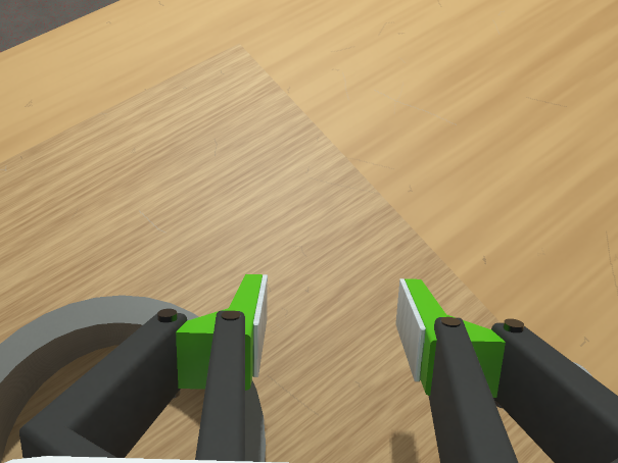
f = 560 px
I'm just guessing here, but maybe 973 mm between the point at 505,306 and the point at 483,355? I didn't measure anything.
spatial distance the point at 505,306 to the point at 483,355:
93 mm.
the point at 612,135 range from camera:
261 mm.
